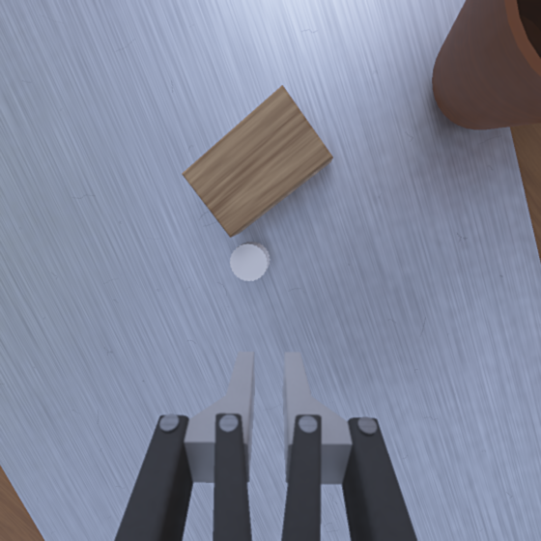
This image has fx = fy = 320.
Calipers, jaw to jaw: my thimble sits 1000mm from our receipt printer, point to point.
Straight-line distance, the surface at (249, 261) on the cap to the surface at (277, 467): 165mm.
